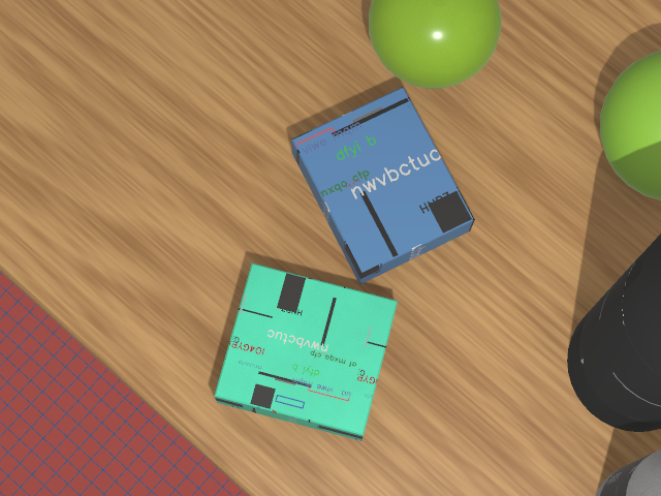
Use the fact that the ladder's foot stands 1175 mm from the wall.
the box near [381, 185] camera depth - 826 mm
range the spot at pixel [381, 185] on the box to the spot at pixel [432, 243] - 42 mm
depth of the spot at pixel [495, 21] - 823 mm
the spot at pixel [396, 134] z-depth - 833 mm
